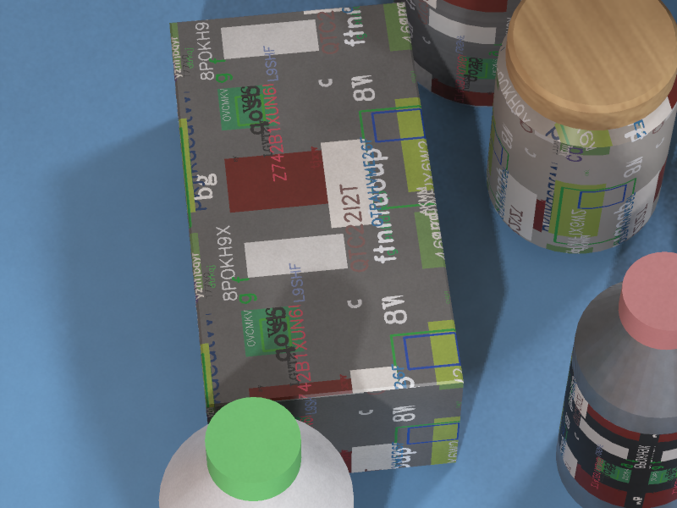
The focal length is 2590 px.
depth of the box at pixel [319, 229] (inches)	36.8
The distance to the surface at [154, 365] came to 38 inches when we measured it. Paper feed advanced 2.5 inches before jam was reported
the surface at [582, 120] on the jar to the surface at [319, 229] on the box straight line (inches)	4
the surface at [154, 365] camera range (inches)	38
